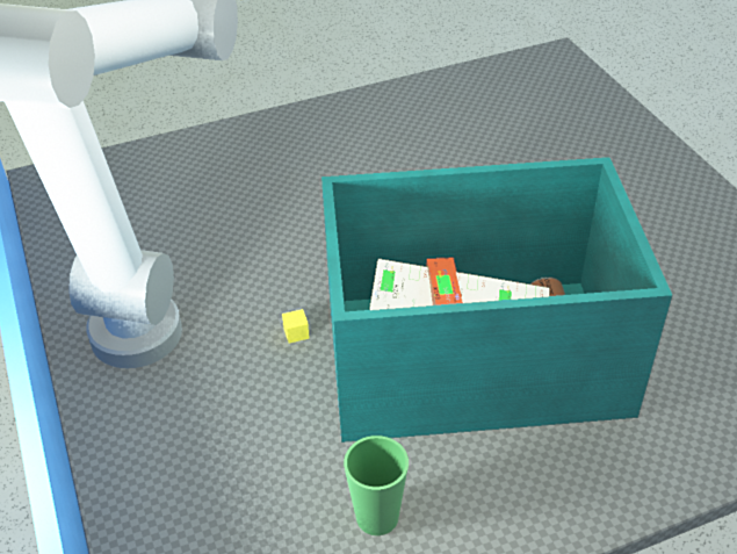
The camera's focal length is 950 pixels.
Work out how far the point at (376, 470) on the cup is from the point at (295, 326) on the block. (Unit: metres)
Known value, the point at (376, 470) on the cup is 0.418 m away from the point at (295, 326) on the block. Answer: 0.418 m, going by the figure you gave.
